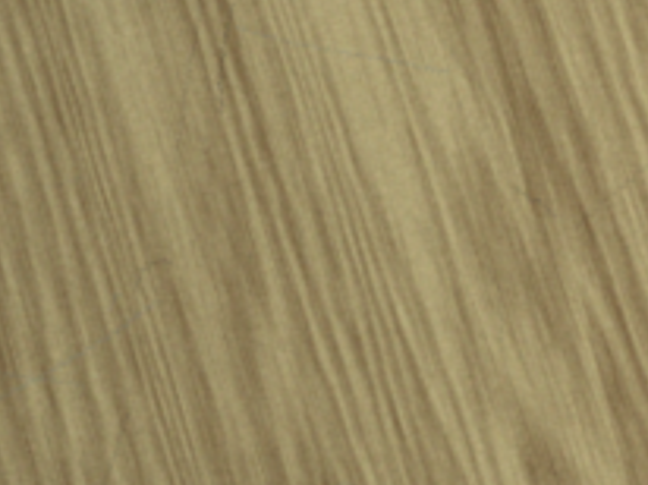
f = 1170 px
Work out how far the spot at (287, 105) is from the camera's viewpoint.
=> It's roughly 208 mm from the lens.
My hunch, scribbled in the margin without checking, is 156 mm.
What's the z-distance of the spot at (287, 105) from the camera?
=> Around 208 mm.
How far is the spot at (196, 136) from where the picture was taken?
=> It's 207 mm away.
